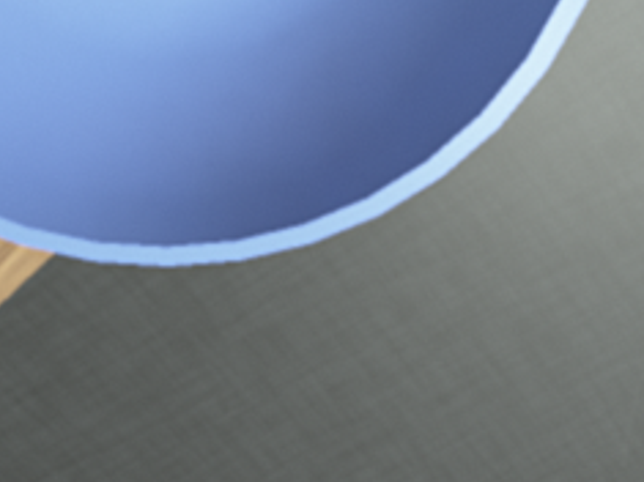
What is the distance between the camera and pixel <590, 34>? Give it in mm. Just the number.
201
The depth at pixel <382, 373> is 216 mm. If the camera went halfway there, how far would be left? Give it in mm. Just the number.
108
